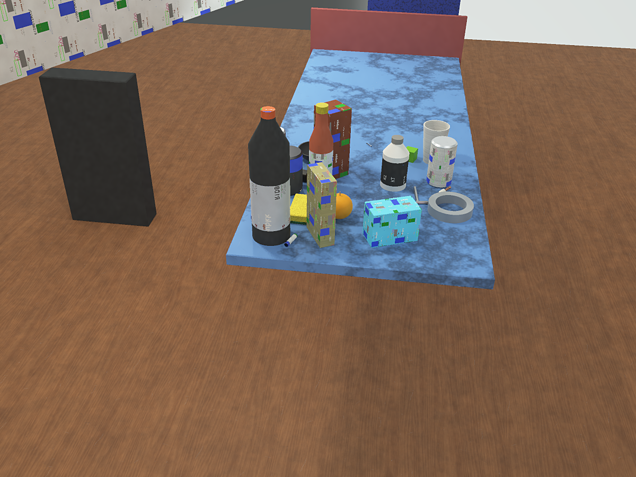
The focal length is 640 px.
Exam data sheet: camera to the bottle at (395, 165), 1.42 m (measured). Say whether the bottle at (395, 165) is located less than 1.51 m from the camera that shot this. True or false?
true
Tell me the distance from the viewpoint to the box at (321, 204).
1.21 m
